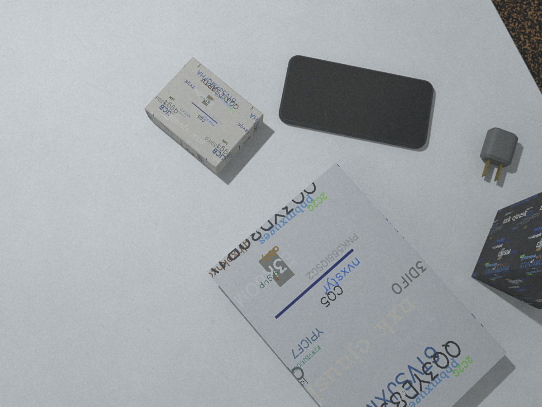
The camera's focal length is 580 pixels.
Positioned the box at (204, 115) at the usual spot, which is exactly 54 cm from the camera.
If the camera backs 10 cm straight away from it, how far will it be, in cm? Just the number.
64

